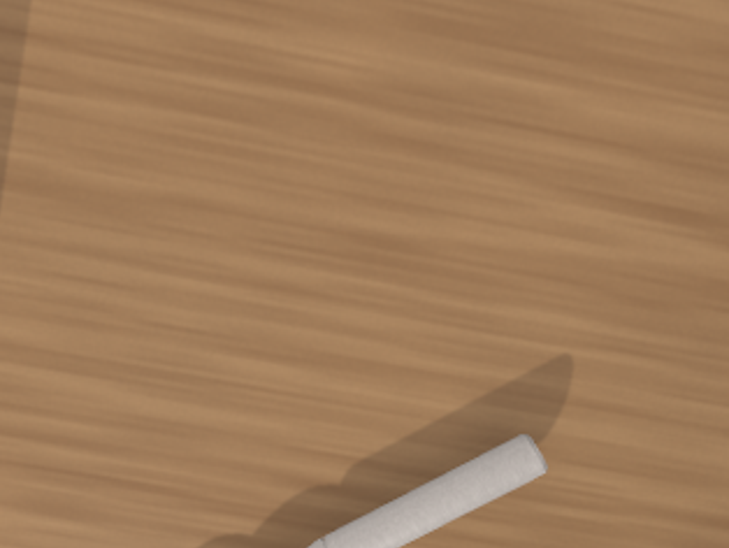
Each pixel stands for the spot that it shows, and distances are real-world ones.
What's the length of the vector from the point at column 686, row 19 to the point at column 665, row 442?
approx 60 millimeters

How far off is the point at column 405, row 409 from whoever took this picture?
It's about 130 millimeters away.

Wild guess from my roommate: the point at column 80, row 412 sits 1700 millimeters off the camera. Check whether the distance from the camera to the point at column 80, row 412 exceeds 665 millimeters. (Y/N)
N

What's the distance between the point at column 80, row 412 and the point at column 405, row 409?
roughly 48 millimeters

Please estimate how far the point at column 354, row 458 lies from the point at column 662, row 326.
They're about 48 millimeters apart.

